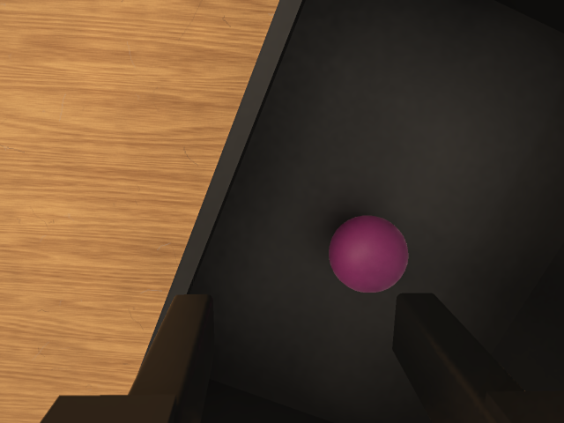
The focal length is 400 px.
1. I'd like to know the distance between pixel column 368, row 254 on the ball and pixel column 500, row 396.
~125 millimeters
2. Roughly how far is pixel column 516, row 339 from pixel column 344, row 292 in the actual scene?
~110 millimeters
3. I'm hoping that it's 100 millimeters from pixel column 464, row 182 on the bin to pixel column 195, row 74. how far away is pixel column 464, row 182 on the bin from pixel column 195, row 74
~167 millimeters
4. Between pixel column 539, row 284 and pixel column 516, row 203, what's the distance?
~55 millimeters
